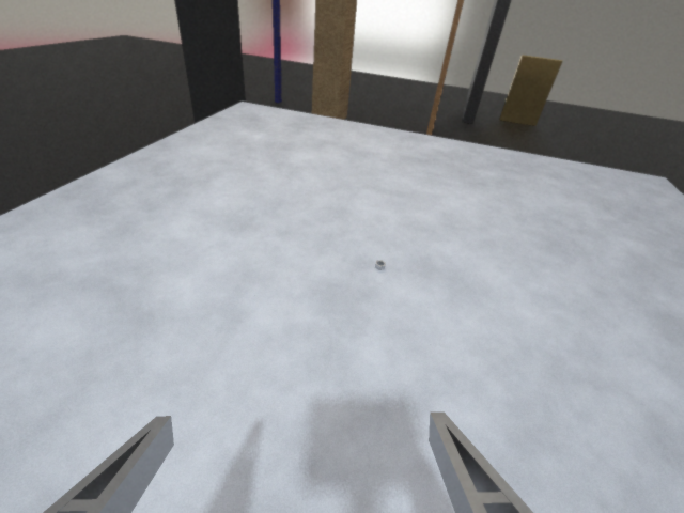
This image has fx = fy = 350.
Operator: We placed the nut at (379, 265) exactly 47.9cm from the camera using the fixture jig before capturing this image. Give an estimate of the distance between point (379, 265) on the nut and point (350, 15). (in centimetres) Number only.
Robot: 351.5
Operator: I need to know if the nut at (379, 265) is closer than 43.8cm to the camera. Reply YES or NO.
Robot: NO
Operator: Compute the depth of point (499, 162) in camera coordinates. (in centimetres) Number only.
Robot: 83.2
